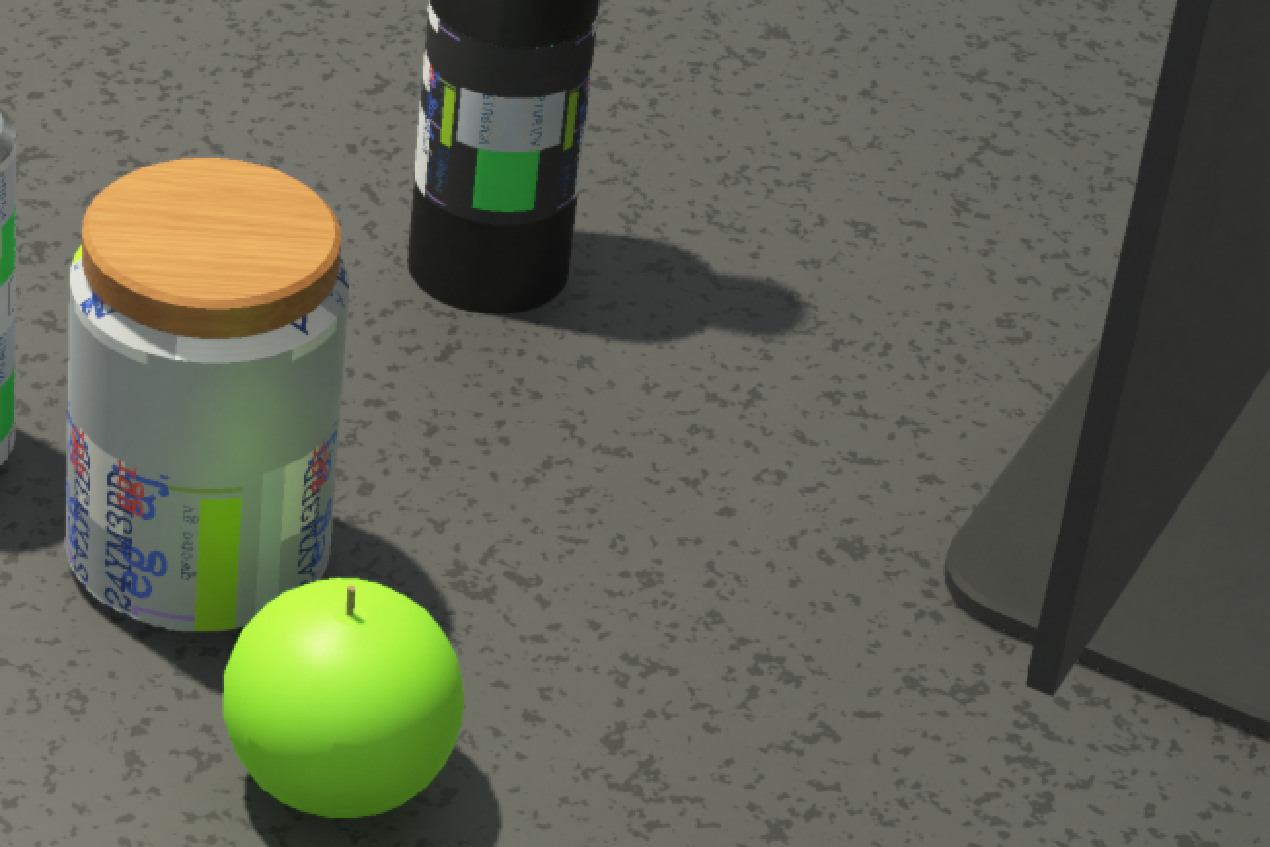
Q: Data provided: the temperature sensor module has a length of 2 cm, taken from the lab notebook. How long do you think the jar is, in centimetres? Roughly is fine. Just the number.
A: 15
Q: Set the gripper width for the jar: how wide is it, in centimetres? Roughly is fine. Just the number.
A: 8
